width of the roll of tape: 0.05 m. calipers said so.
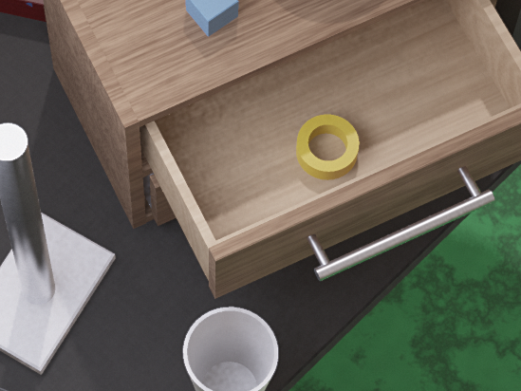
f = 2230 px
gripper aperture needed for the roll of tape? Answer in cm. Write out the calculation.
True size = 5.0 cm (from the question)
There's nothing to calculate: the width is 5.0 cm.
